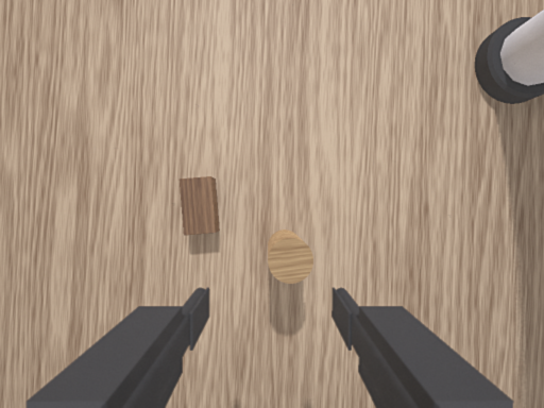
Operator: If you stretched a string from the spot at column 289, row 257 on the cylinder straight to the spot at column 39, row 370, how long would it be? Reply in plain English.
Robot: The spot at column 289, row 257 on the cylinder and the spot at column 39, row 370 are 31.4 cm apart.
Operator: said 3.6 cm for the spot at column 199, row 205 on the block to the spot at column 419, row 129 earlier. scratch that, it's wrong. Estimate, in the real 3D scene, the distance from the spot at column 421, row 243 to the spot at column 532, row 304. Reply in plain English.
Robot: The distance from the spot at column 421, row 243 to the spot at column 532, row 304 is 14.9 cm.
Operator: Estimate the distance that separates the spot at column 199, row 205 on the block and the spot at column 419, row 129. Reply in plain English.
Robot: The straight-line distance between the spot at column 199, row 205 on the block and the spot at column 419, row 129 is 26.3 cm.
